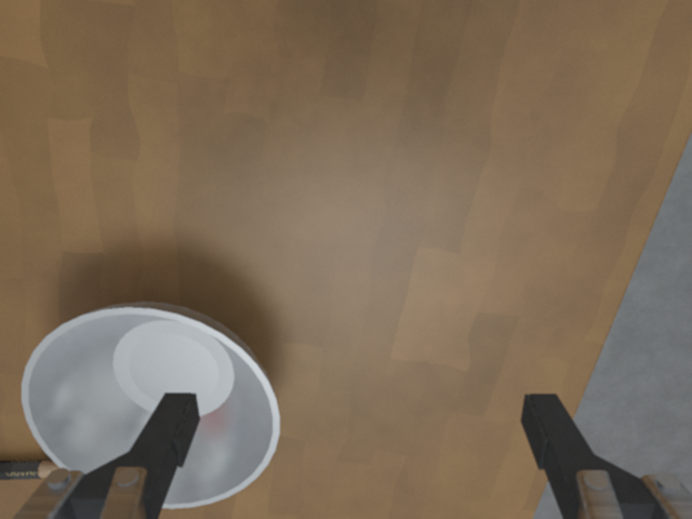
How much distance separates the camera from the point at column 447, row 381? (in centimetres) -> 29.5cm
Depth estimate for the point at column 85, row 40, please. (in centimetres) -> 22.5cm
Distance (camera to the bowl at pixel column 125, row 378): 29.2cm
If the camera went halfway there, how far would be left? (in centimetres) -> 14.6cm
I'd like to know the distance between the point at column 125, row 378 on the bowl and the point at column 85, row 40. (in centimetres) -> 16.4cm
